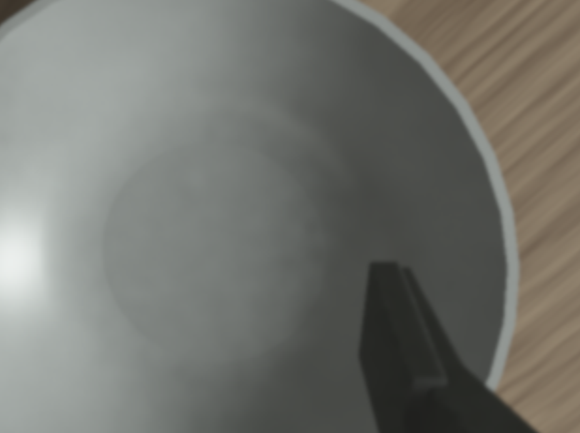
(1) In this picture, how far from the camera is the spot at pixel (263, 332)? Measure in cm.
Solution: 26.2 cm
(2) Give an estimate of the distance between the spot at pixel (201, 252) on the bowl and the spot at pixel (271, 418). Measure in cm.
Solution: 6.3 cm
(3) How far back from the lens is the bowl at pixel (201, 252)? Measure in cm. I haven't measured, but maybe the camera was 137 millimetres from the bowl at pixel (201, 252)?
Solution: 25.8 cm
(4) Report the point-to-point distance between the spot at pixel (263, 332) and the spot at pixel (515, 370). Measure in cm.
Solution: 8.7 cm
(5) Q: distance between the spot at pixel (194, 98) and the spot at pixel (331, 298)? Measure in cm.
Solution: 8.2 cm
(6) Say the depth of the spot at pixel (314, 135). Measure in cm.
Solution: 24.6 cm
